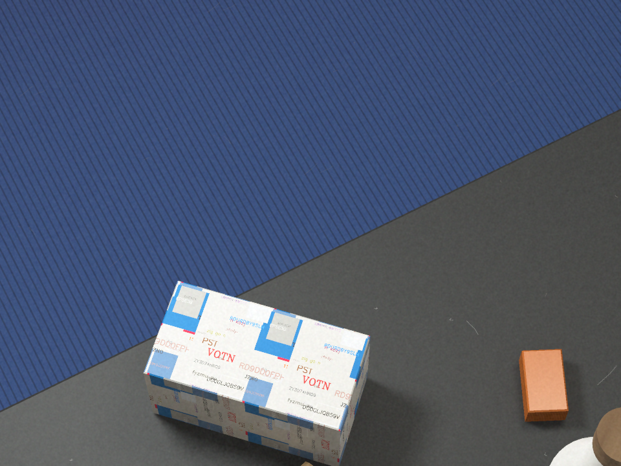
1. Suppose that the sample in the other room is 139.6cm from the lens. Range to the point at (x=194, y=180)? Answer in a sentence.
The range from the camera to the point at (x=194, y=180) is 208.8cm.
